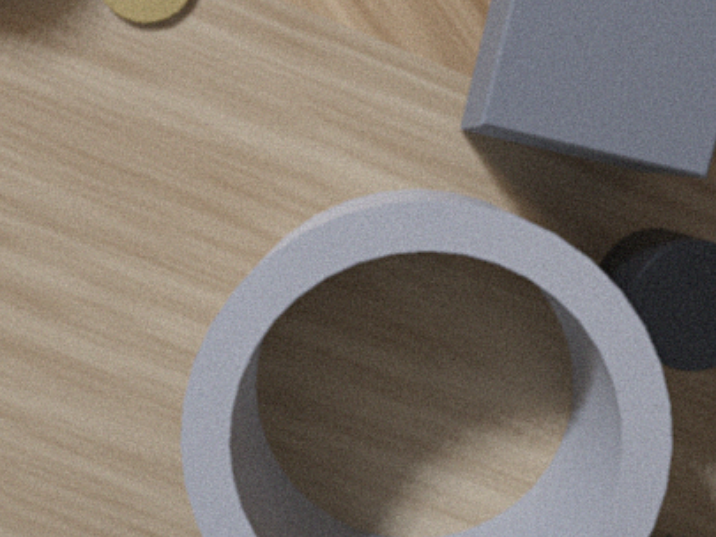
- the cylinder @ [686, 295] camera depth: 8.3 in.
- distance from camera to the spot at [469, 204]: 7.6 in.
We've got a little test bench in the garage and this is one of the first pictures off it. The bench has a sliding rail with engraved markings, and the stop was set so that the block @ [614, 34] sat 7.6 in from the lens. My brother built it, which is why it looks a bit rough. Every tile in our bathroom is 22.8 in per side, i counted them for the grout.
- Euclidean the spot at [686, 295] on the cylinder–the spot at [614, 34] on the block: 2.2 in.
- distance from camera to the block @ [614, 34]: 7.6 in.
